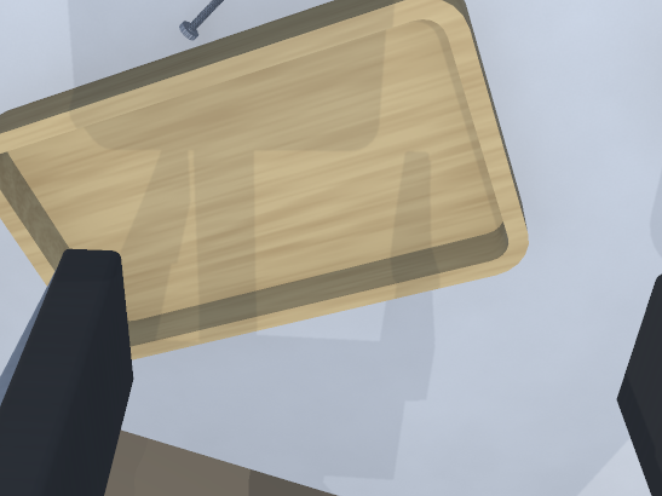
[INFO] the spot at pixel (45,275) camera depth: 36.7 cm
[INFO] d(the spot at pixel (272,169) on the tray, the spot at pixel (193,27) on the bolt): 6.4 cm
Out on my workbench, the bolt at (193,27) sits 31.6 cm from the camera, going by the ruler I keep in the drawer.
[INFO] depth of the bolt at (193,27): 31.6 cm
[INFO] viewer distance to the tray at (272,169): 35.1 cm
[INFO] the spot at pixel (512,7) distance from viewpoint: 31.1 cm
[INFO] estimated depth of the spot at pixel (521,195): 35.6 cm
